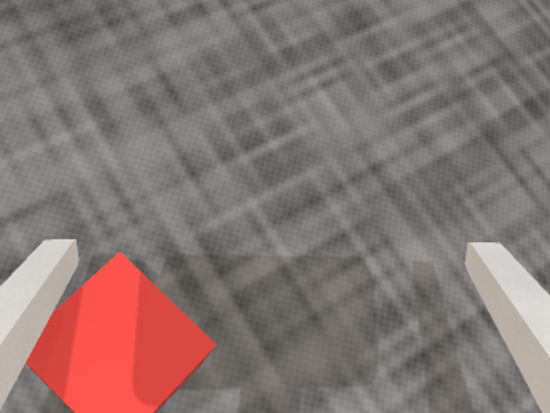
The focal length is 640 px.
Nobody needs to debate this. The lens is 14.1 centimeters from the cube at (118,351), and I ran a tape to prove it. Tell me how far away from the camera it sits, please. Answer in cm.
14.1 centimeters
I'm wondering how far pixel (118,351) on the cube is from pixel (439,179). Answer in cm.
12.3 centimeters
